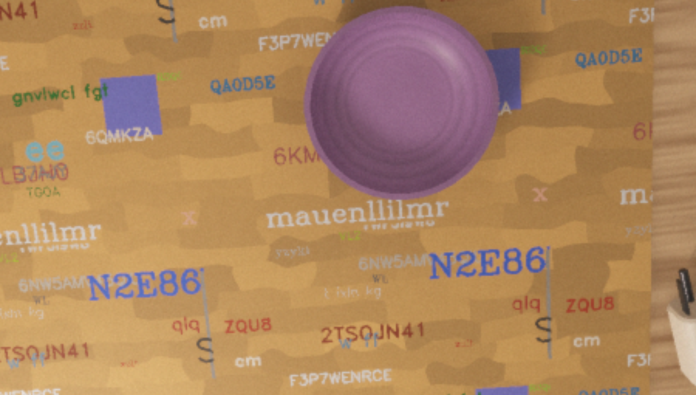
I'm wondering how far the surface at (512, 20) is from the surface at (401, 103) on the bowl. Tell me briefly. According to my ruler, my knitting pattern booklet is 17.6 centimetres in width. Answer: I get 6.7 centimetres.
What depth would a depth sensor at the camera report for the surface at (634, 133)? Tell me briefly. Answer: The depth is 39.7 centimetres.
